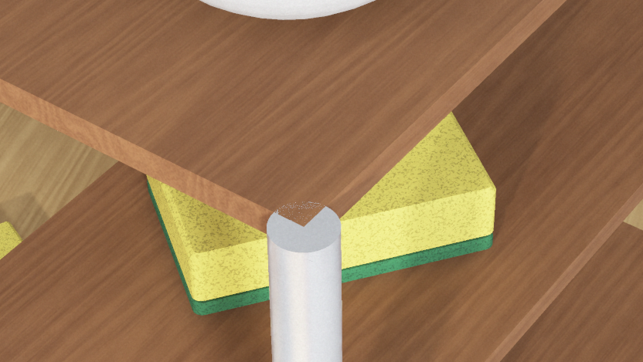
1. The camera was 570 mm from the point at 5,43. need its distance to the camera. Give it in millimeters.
570 mm
